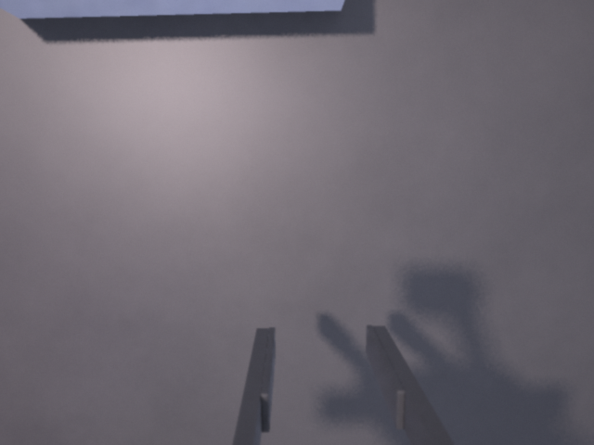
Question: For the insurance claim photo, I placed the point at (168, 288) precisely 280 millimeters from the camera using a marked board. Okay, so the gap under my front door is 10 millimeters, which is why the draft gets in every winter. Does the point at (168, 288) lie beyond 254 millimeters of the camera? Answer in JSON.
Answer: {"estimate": true}

